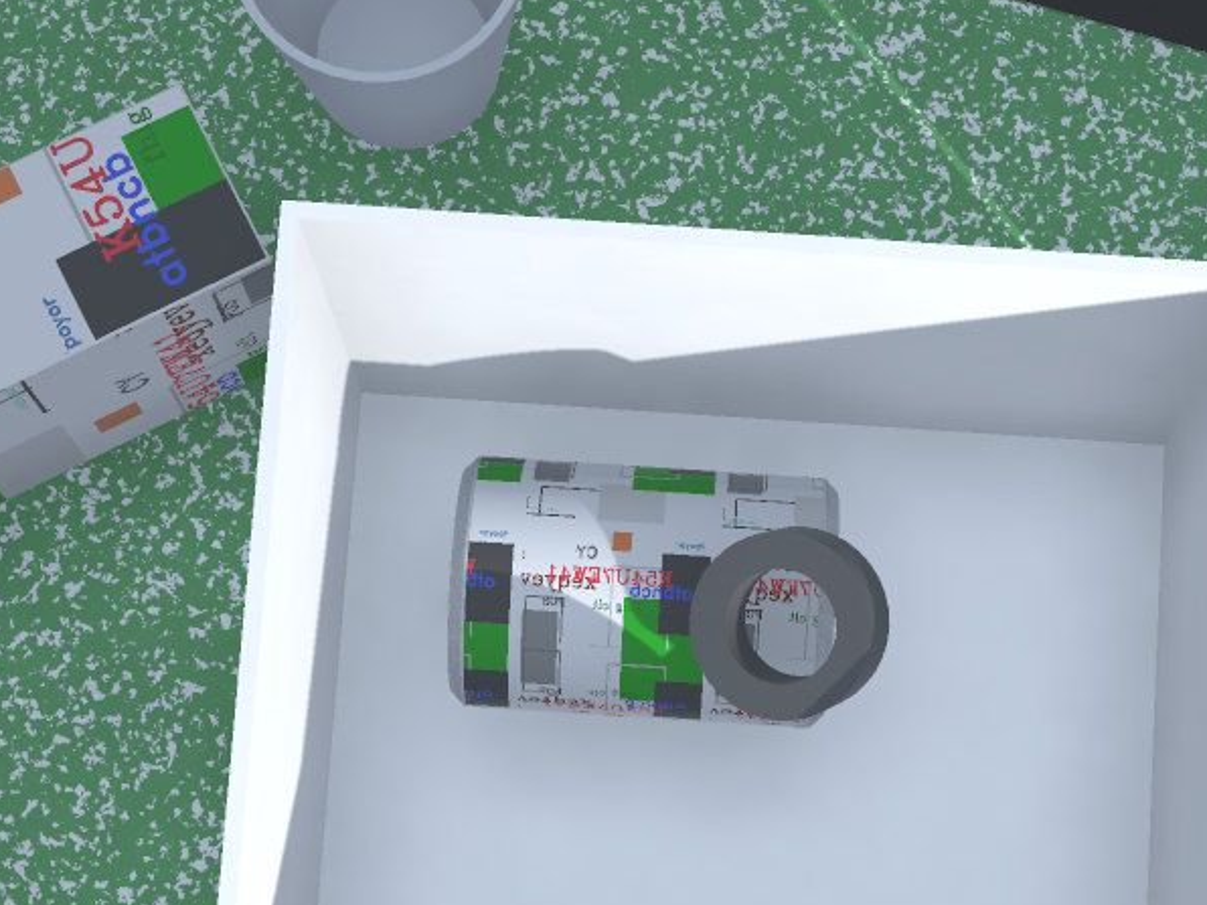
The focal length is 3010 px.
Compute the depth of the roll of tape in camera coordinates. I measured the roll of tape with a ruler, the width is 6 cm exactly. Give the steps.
Physical span = 6.0 cm (from the question)
Edge pixels: (696, 659), (882, 585)
Span in the image = sqrt((882 - 696)^2 + (659 - 585)^2) = 200 px
Depth = focal length * physical span / span in the image = 3010 * 6.0 / 200 = 90.3 cm
